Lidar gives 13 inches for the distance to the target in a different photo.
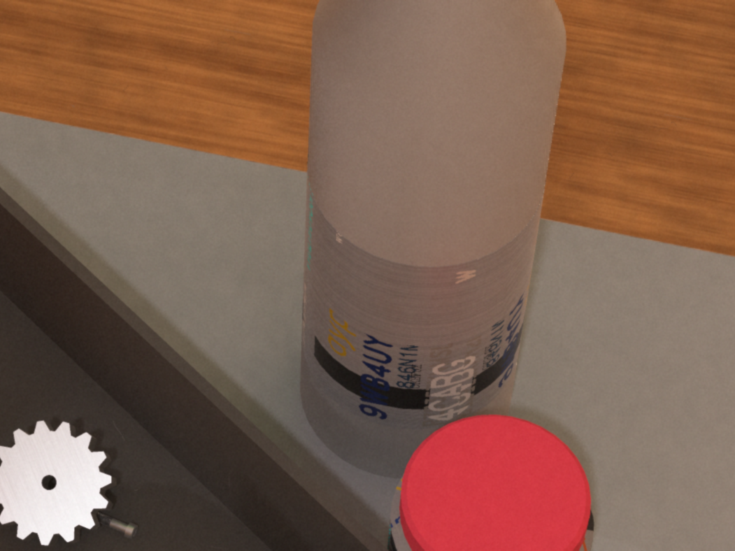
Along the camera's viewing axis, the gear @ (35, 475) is 42 inches out.
